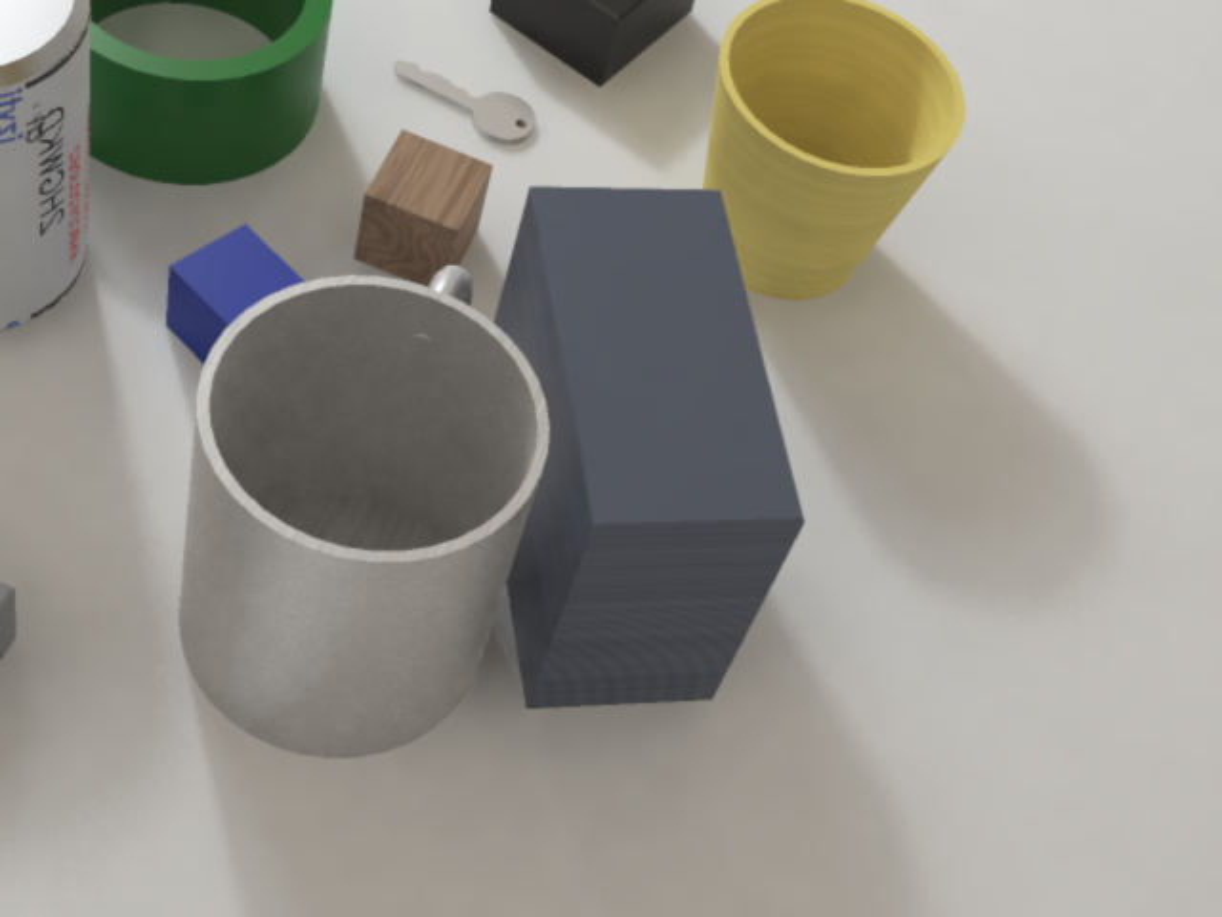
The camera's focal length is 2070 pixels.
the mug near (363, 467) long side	133 mm.
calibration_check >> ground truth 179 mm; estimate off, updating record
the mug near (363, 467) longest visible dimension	179 mm.
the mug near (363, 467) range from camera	811 mm.
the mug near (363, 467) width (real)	112 mm.
